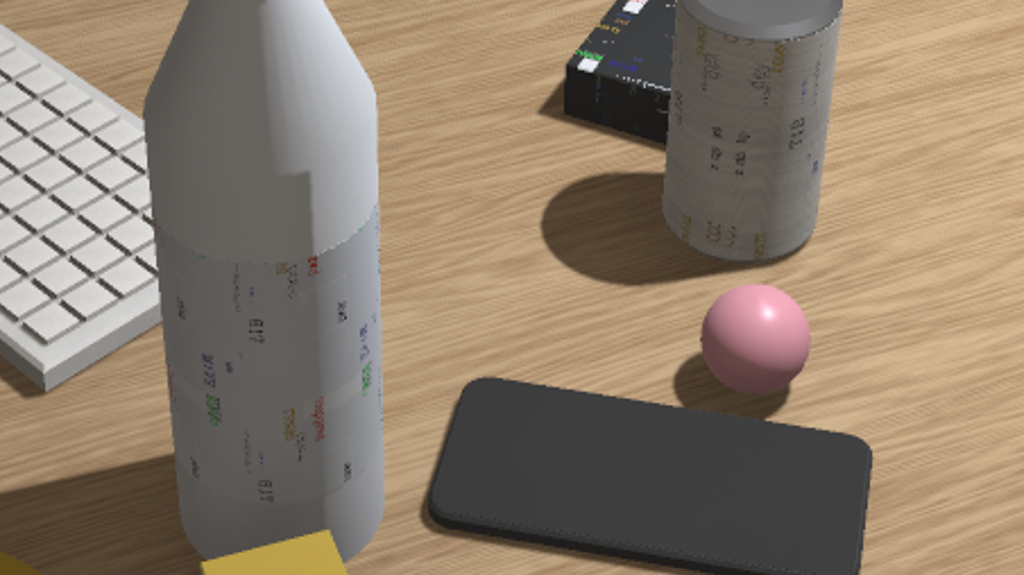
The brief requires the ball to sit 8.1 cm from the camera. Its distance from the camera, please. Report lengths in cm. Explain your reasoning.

Actual span: about 4.1 cm
Opposite edges: (716, 300), (793, 377)
Span in pixels = sqrt((793 - 716)^2 + (377 - 300)^2) = 109 px
Focal length: about 2330 px
Distance from the camera = focal length * actual span / span in pixels = 2330 * 4.1 / 109 = 87.6 cm
